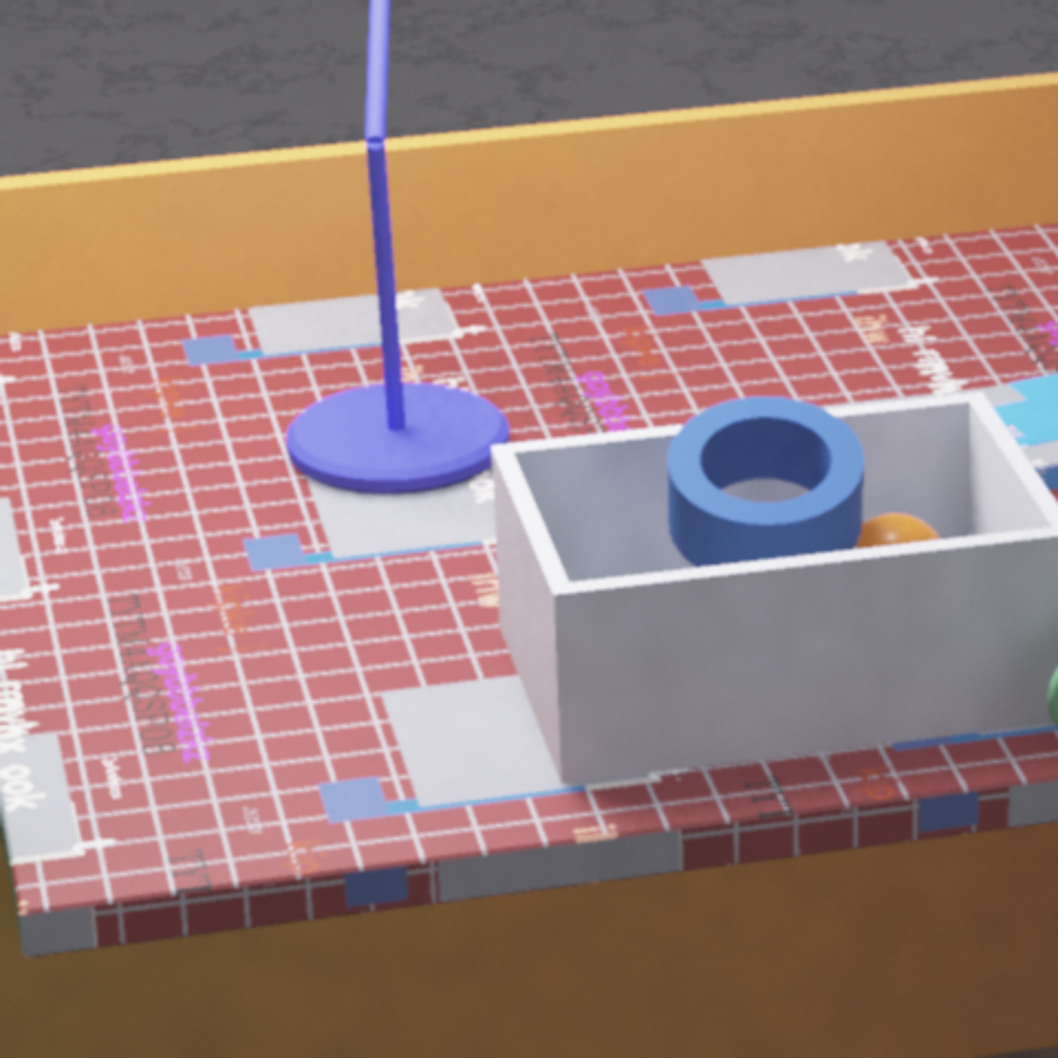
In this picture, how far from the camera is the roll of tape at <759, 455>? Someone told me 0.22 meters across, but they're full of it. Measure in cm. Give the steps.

Physical span ≈ 11.1 cm
Edge pixels: (668, 482), (862, 482)
Span in the image = 862 - 668 = 194 px
Focal length ≈ 4560 px
Depth = focal length · physical span / span in the image = 4560 · 11.1 / 194 = 260.9 cm
